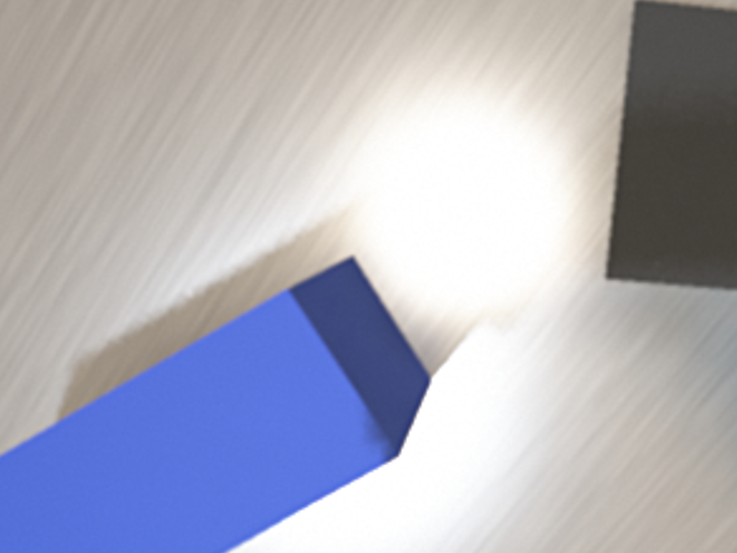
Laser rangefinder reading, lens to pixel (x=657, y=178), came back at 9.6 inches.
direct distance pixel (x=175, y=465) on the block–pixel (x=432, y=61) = 5.9 inches
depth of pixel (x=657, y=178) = 9.6 inches
